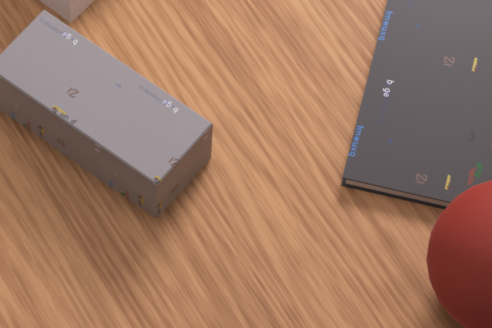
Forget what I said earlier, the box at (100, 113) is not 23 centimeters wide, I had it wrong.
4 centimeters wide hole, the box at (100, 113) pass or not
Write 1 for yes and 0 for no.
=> 0
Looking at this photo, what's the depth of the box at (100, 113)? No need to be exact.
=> 118 centimeters
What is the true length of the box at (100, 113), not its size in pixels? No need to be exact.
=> 12 centimeters
